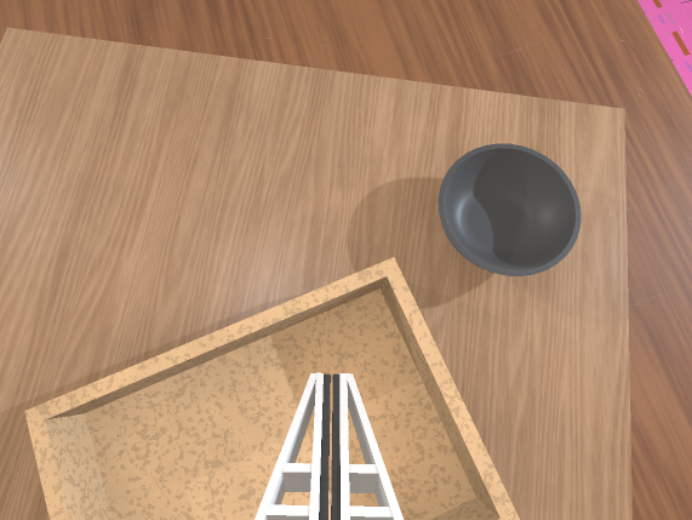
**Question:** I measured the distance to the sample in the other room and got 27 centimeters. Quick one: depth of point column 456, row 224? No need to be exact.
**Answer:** Point column 456, row 224 sits about 25 centimeters away.

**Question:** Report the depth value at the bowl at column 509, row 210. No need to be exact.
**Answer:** It's 25 centimeters away.

